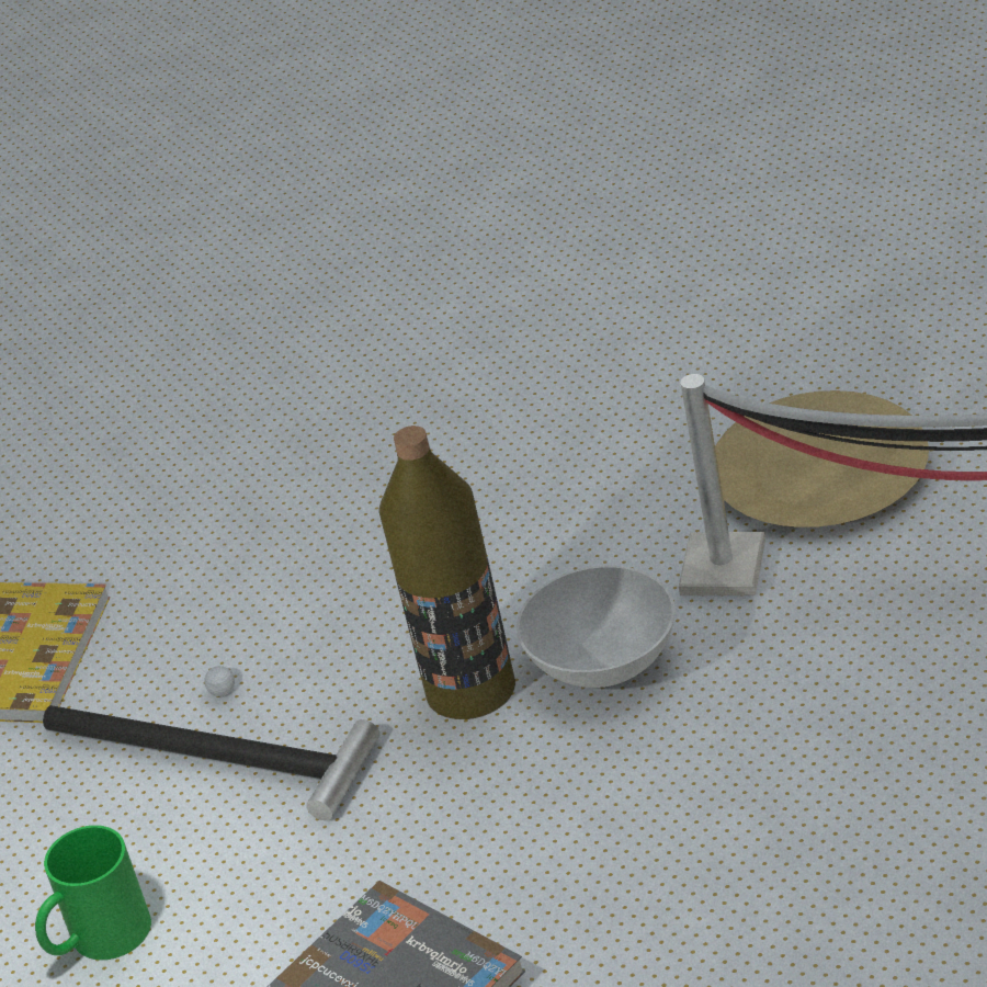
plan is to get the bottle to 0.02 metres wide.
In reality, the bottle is 0.08 metres wide.
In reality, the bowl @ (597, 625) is 0.15 metres wide.
